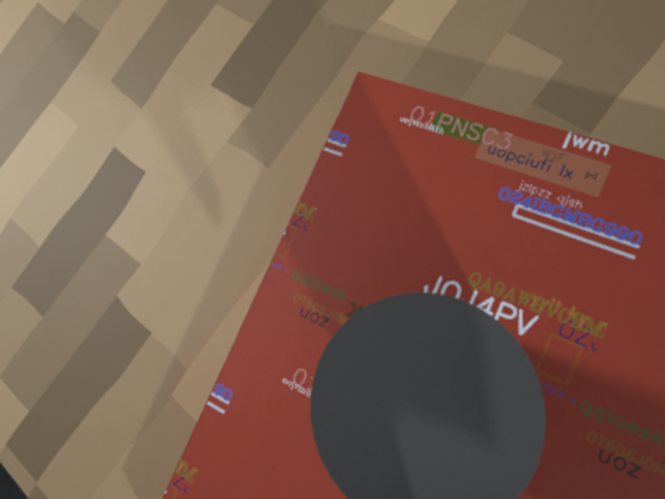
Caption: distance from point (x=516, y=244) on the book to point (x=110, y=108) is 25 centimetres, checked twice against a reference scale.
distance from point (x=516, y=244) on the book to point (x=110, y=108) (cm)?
25 cm

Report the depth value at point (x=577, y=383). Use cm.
18.2 cm

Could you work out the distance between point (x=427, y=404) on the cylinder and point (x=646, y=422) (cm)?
11.4 cm

